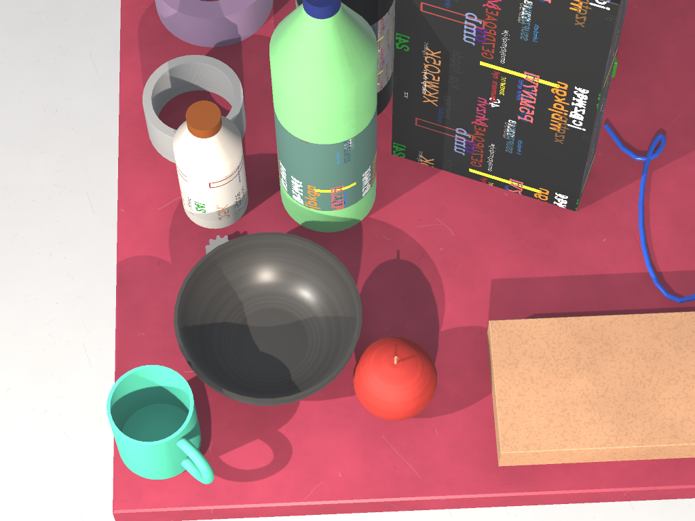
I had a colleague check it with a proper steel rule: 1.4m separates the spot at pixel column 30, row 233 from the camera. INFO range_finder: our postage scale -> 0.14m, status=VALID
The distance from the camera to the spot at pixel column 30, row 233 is 1.4m.
